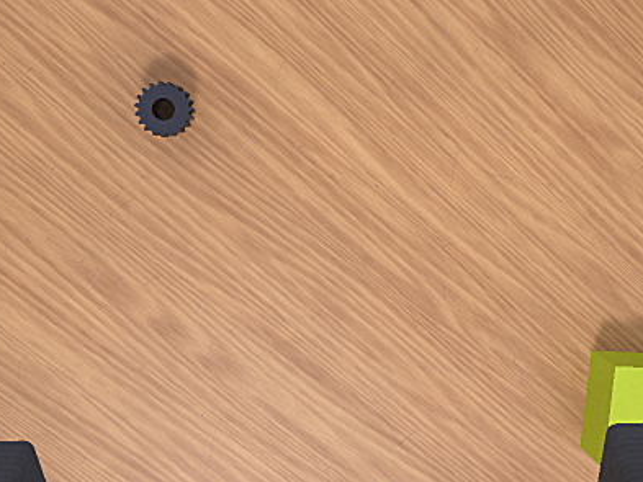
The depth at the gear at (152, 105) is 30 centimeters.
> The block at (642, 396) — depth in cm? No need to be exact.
The depth is 32 centimeters.
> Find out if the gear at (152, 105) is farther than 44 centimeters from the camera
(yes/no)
No
